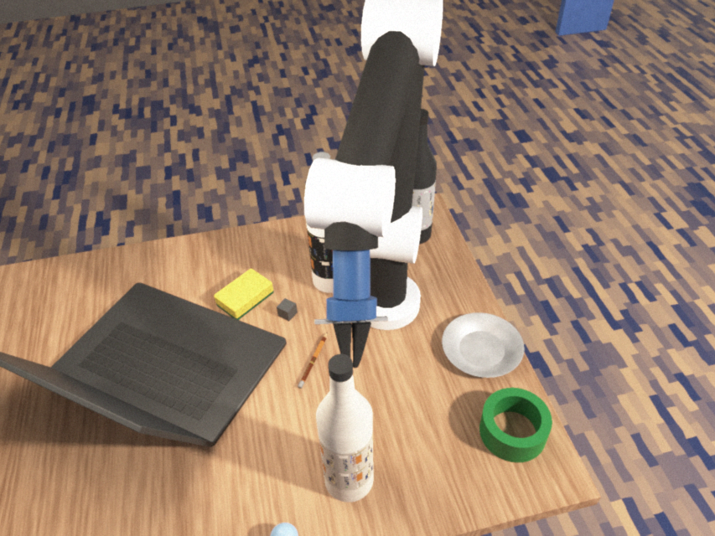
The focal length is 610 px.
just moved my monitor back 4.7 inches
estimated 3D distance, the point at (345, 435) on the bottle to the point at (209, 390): 14.2 inches.
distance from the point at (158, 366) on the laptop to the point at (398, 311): 17.5 inches.
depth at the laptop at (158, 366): 43.5 inches.
